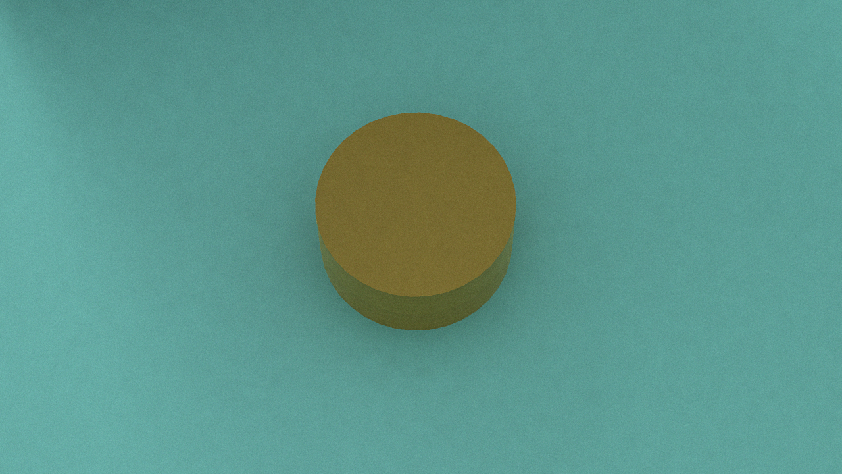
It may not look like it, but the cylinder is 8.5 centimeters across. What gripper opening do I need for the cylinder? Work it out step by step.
Physical size ≈ 8.5 cm (given)
No estimate is needed, so the answer is 8.5 cm.
